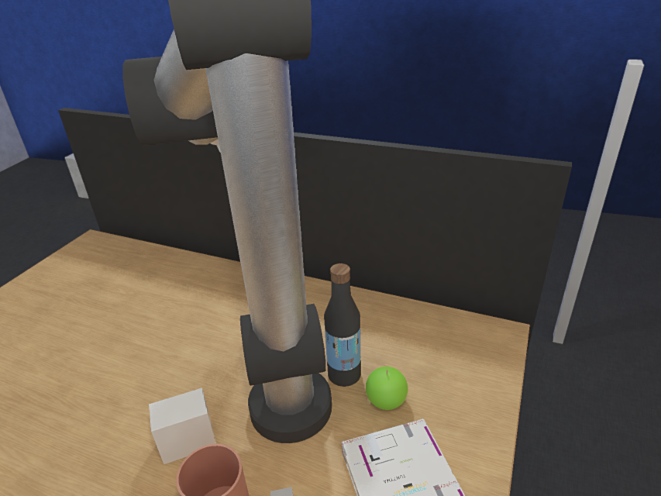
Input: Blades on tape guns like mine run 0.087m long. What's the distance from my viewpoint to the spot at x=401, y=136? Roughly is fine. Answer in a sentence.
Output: It's roughly 3.03m from the lens.
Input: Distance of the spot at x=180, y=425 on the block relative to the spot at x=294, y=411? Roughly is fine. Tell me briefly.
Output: Roughly 0.17m.
